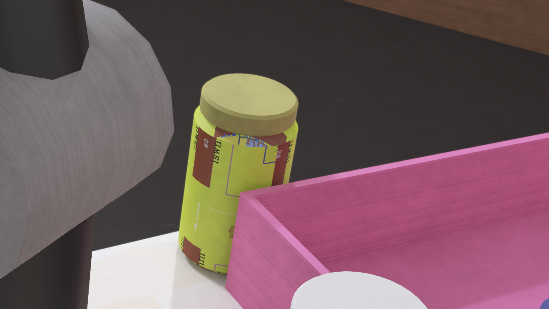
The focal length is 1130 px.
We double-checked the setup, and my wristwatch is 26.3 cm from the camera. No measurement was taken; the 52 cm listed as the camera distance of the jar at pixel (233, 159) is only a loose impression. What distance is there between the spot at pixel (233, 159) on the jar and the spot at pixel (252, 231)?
approx. 4.7 cm
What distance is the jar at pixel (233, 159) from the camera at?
approx. 71.1 cm
